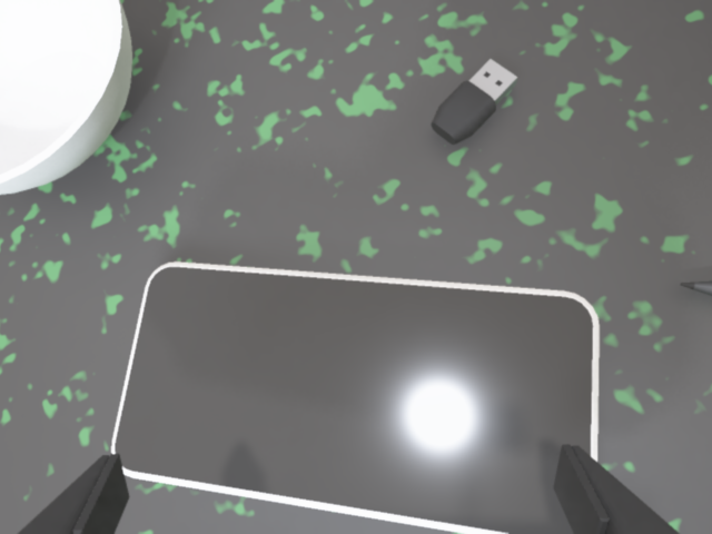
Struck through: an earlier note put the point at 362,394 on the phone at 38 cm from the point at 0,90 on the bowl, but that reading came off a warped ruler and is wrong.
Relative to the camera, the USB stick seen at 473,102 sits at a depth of 19 cm.
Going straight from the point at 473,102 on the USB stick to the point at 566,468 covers 12 cm.
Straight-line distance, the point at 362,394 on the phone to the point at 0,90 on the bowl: 20 cm.
